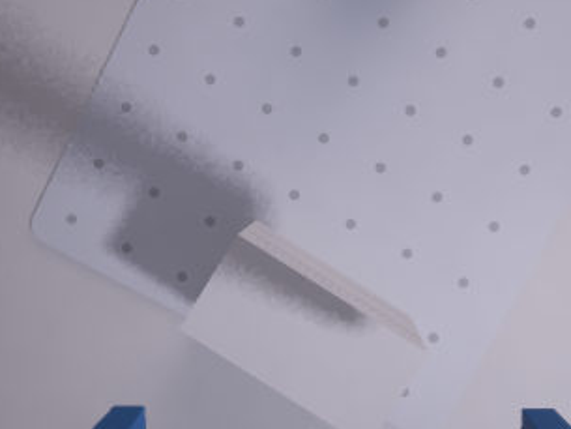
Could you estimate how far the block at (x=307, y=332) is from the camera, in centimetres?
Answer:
20.7 cm
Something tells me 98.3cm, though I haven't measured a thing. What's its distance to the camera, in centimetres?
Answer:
20.7 cm
